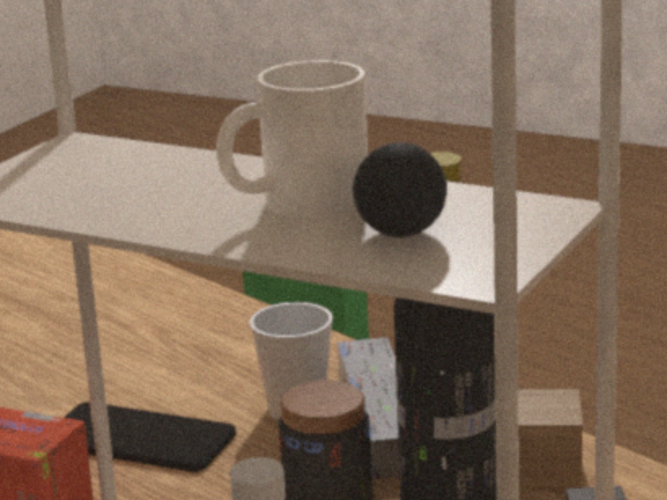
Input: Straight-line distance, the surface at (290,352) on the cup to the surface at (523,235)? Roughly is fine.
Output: 47 cm
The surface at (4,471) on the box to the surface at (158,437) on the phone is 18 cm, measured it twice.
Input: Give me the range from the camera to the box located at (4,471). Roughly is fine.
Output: 124 cm
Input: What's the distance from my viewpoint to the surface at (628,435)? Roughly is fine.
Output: 303 cm
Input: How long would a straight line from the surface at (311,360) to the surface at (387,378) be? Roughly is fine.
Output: 7 cm
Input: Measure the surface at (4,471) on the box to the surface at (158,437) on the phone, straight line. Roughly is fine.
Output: 18 cm
